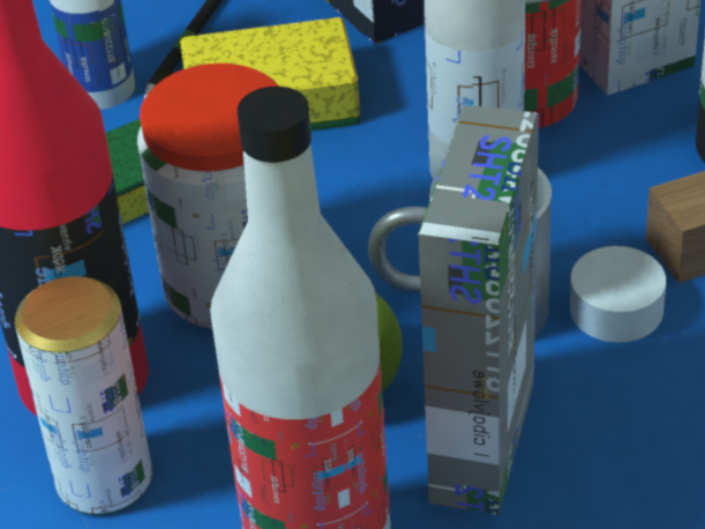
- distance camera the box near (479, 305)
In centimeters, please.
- It's roughly 89.2 cm from the lens.
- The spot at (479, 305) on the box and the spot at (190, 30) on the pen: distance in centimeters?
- Just about 48.9 cm.
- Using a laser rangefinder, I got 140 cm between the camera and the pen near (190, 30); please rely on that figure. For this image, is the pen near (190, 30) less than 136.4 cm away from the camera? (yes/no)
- No.
